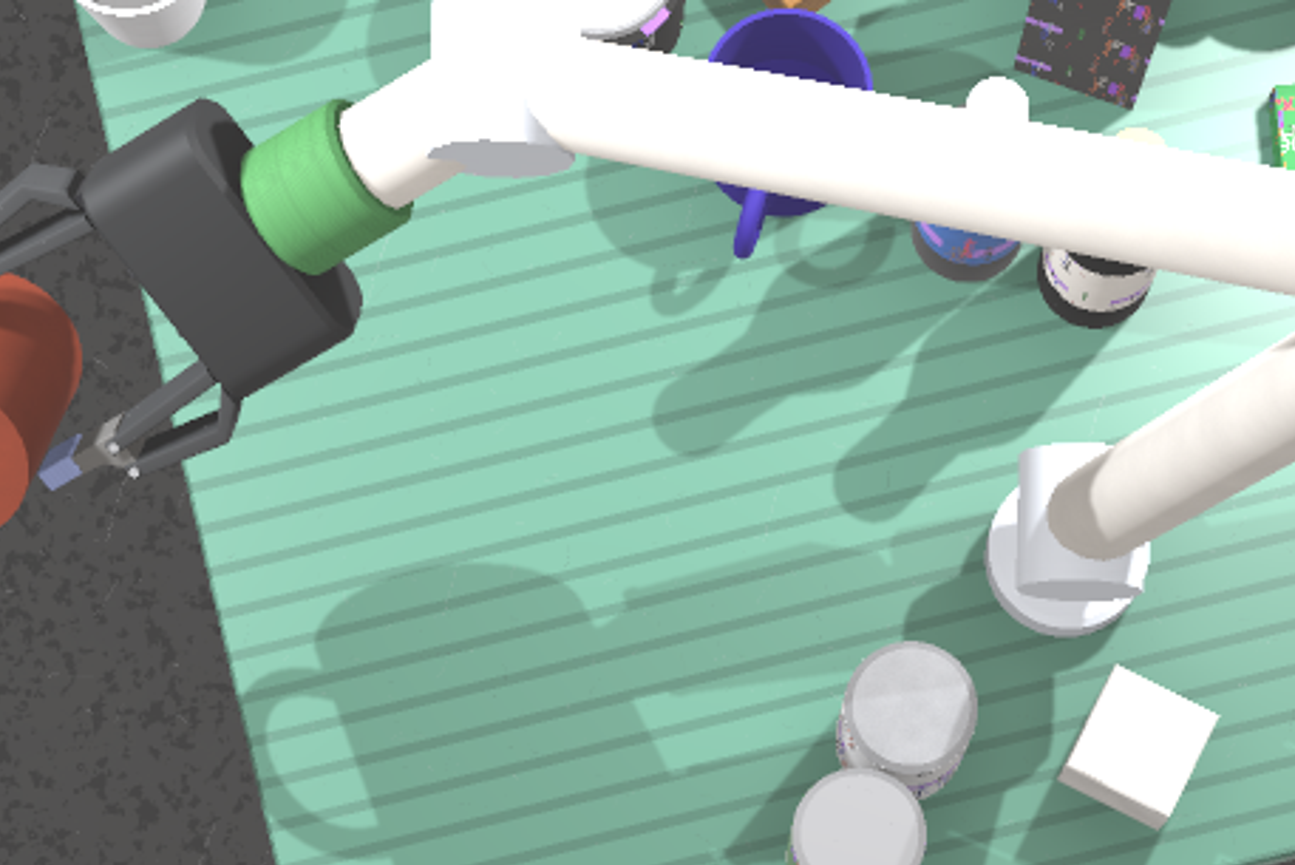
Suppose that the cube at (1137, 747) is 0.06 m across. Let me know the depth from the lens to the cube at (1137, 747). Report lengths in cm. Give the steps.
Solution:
Real span ≈ 6.0 cm (your figure)
Opposite edges: (1086, 721), (1188, 772)
Span in pixels = √((1188 − 1086)² + (772 − 721)²) = 114 px
Focal length ≈ 4750 px
Depth = focal length × real span ÷ span in pixels = 4750 × 6.0 ÷ 114 = 250.0 cm
